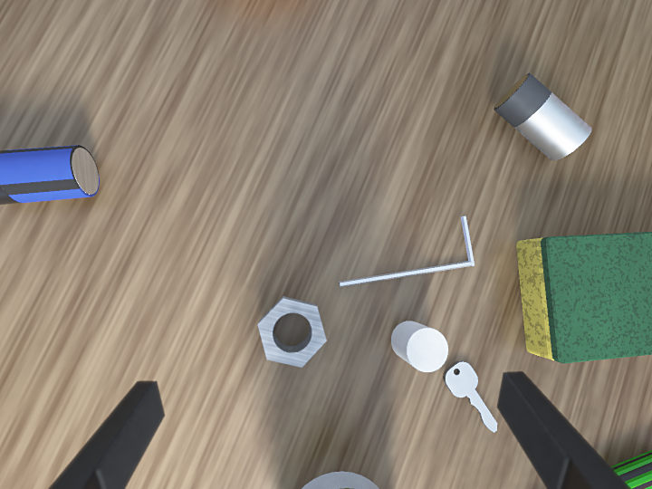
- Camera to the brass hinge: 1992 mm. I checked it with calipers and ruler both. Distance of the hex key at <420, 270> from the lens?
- 202 mm
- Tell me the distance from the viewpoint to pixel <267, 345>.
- 174 mm
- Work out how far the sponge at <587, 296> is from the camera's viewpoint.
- 188 mm
